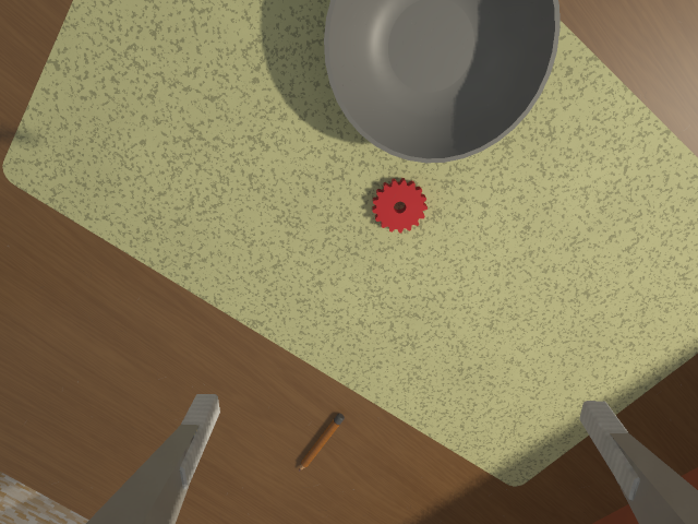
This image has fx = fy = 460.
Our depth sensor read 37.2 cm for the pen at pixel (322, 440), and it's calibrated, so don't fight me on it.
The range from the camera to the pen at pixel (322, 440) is 37.2 cm.
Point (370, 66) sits 25.3 cm from the camera.
